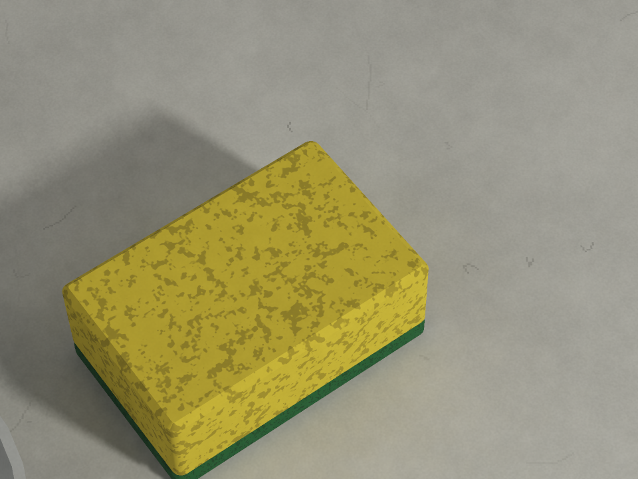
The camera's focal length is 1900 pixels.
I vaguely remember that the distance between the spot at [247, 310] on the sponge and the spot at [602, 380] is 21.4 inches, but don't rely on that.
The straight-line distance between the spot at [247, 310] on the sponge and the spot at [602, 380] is 4.2 inches.
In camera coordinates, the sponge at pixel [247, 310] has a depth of 20.5 inches.
